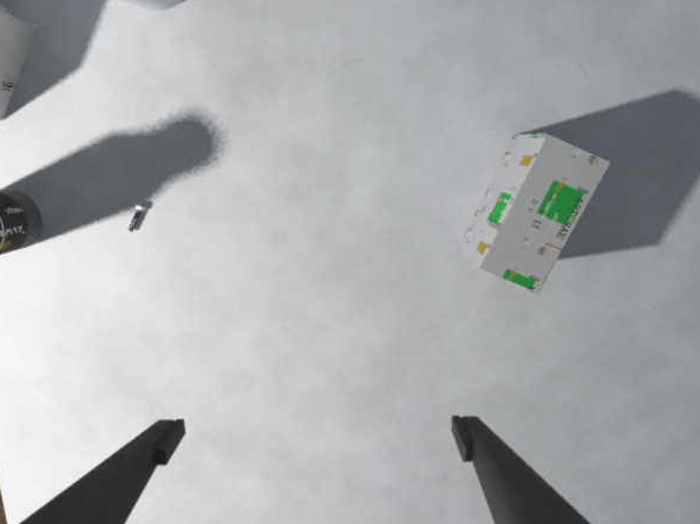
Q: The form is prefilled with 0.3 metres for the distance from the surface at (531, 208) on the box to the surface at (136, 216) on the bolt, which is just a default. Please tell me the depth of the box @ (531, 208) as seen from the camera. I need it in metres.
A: 0.256 metres or so.
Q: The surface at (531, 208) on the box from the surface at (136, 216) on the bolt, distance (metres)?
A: The distance is about 0.273 metres.
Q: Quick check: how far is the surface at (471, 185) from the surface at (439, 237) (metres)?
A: About 0.043 metres, straight-line.
